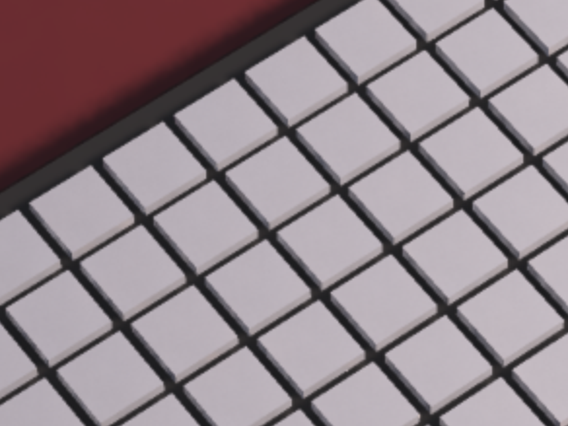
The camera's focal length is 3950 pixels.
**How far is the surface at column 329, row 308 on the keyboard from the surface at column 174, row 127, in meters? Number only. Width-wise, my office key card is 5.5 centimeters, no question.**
0.058

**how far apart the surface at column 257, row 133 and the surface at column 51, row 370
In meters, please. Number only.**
0.072

